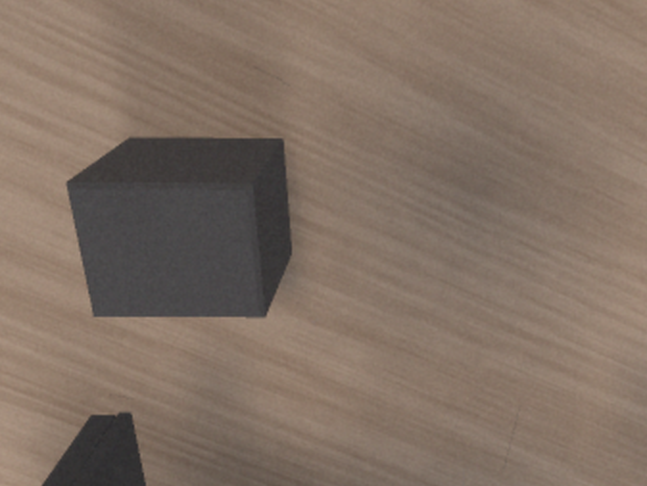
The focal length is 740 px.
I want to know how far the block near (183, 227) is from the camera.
around 154 mm
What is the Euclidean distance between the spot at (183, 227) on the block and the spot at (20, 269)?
around 73 mm
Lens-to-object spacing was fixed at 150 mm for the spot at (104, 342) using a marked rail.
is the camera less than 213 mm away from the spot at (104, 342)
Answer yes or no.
yes
